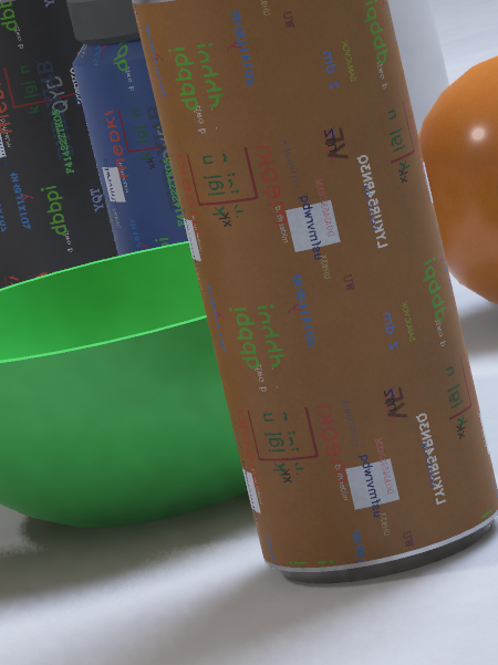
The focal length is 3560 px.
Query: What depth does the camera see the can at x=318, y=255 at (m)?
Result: 0.74 metres
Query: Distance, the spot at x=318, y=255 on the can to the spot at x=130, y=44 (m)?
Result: 0.277 metres
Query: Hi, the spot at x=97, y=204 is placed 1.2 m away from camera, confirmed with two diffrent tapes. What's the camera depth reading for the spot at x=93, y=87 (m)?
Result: 1.043 metres
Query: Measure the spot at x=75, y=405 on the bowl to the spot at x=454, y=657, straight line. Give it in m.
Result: 0.165 metres
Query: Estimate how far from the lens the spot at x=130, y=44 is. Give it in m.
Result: 1.033 metres
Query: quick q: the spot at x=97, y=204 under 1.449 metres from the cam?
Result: yes
